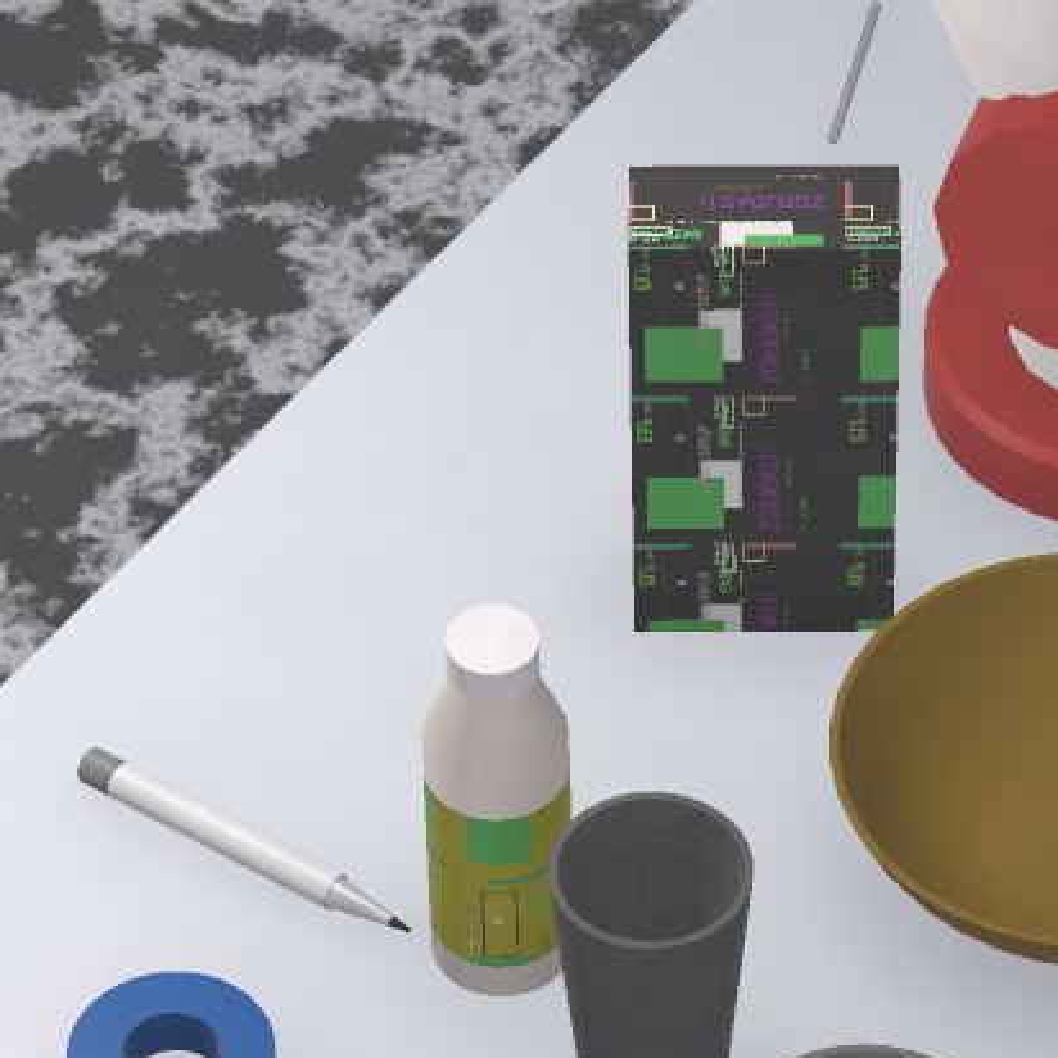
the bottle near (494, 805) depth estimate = 2.45m
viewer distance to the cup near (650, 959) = 2.39m
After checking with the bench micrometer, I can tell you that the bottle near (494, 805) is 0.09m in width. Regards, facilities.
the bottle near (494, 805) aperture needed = 0.09m
